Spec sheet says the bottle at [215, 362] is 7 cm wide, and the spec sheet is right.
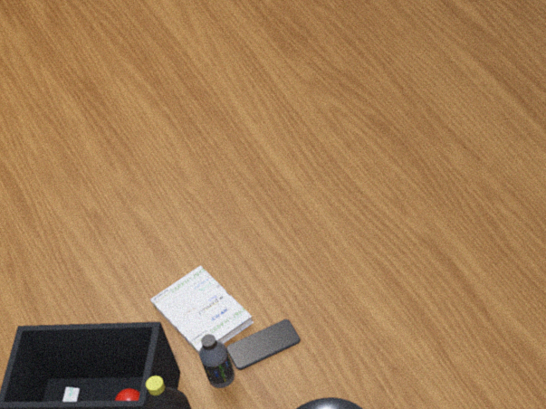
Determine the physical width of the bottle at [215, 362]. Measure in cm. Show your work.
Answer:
Actual size = 7.0 cm, as given
No estimate is needed, so the answer is 7.0 cm.
